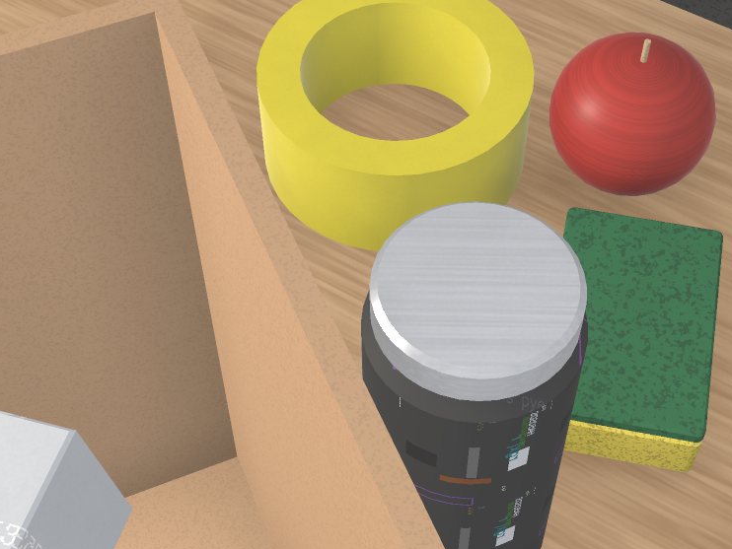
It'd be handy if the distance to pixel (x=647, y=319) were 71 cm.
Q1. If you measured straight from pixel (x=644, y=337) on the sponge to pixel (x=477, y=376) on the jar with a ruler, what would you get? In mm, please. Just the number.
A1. 163

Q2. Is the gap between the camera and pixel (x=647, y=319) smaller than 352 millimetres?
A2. No.

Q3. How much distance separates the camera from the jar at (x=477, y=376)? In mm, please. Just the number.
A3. 346

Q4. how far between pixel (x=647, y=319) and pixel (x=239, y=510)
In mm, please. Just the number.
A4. 163

